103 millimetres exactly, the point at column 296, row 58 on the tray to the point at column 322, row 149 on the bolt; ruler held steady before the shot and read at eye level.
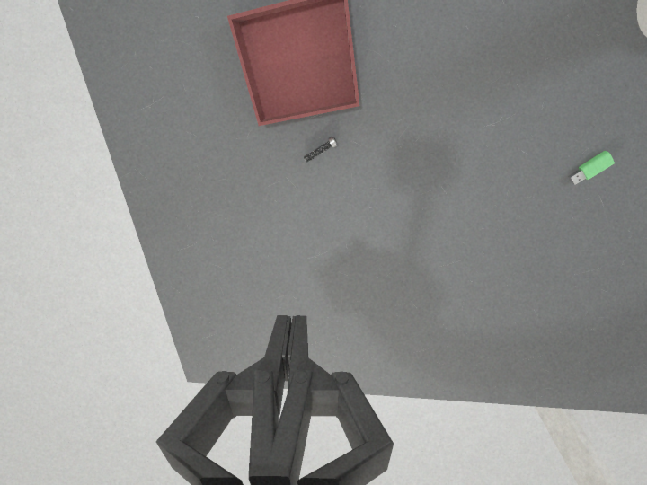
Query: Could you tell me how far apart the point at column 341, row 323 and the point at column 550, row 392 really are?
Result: Straight line: 495 millimetres.
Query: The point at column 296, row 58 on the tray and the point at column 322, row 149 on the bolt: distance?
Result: 103 millimetres
